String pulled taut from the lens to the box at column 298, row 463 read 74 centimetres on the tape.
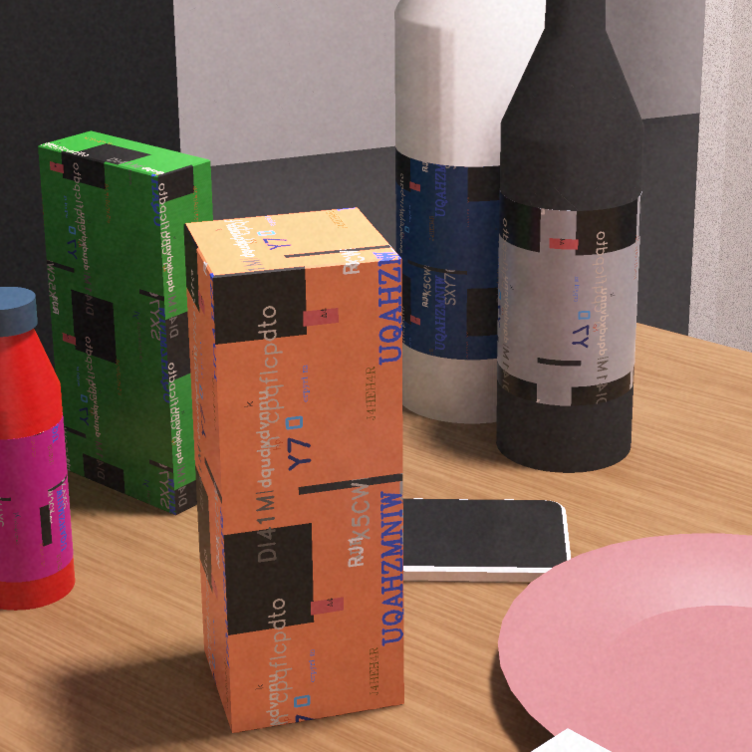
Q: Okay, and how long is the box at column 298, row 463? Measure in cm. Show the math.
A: Distance = 74.0 cm, as given
Opposite edges: (290, 213), (315, 718)
Span in the image = √((315 − 290)² + (718 − 213)²) = 506 px
Focal length ≈ 1770 px
True span = distance × span in the image / focal length = 74.0 × 506 / 1770 = 21.2 cm
